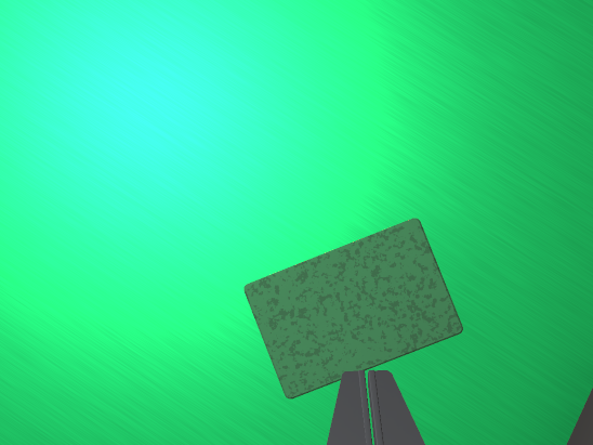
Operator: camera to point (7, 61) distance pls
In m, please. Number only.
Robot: 0.451
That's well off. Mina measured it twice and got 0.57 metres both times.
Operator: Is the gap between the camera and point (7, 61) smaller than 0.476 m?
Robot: No.
